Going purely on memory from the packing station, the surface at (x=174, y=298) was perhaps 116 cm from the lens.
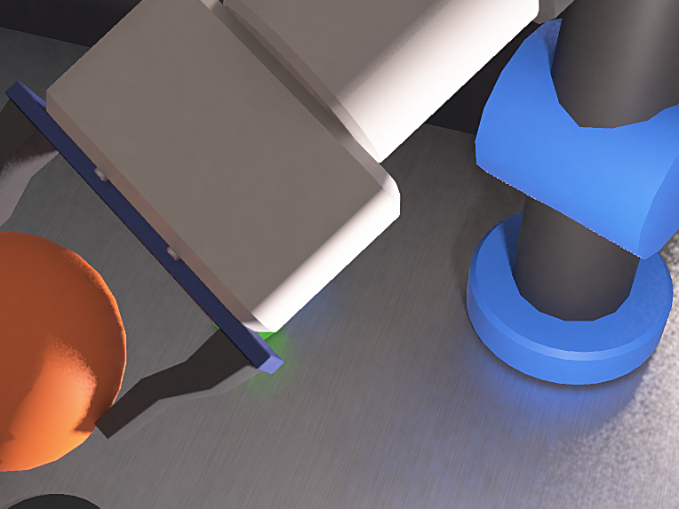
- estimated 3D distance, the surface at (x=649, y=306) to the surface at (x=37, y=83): 53 cm
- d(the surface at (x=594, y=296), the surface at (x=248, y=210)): 48 cm
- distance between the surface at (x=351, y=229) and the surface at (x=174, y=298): 53 cm
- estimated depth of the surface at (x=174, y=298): 88 cm
